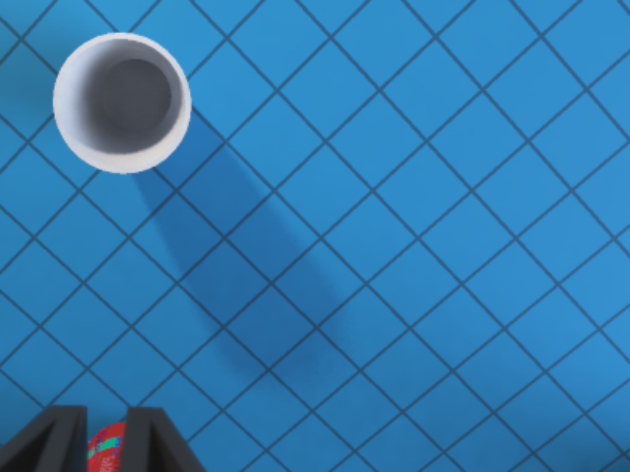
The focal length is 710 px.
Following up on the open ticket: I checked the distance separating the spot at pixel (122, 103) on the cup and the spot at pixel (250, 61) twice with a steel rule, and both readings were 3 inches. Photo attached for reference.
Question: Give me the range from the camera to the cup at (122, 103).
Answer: Roughly 15.4 inches

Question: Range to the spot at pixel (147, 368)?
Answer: Roughly 17.2 inches

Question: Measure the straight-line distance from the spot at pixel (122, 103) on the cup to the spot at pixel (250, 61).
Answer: 3 inches

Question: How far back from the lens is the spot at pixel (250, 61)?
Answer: Roughly 15.8 inches

